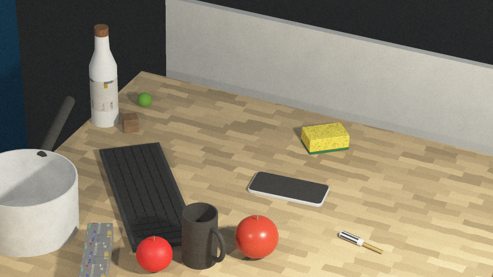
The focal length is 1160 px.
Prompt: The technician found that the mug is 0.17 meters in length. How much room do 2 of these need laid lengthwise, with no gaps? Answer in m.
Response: That would be 0.34 meters.

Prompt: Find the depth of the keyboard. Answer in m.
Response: The depth is 3.2 meters.

